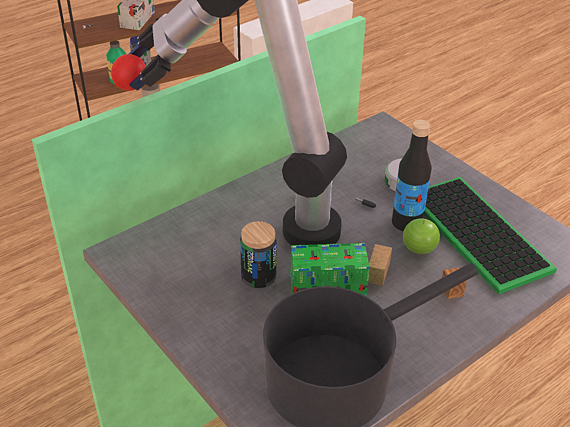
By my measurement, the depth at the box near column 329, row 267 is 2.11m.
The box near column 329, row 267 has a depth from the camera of 2.11m.
